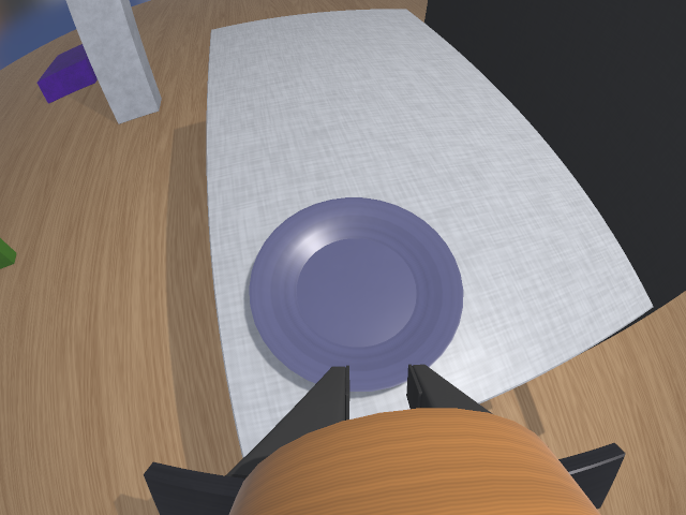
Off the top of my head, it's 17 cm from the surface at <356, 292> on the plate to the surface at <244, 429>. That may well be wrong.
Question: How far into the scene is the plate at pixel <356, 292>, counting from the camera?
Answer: Its depth is about 37.9 cm.

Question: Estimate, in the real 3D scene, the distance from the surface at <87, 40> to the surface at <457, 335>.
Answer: Around 185 cm.

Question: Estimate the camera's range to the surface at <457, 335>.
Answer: About 35.9 cm from the camera.

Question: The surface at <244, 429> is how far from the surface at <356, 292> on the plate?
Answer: My estimate is 18.9 cm.

